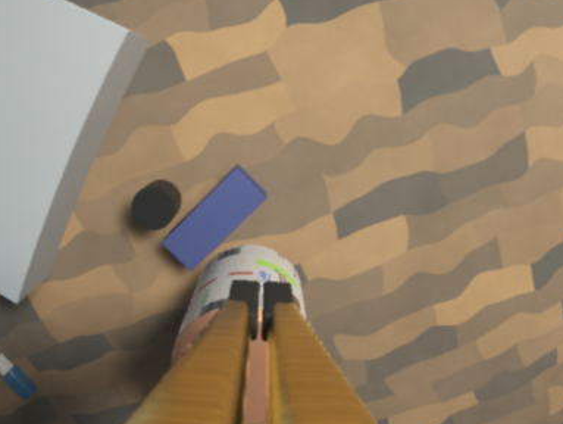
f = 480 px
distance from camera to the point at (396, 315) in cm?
34.6 centimetres

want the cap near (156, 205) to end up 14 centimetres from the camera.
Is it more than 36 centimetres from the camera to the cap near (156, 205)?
no

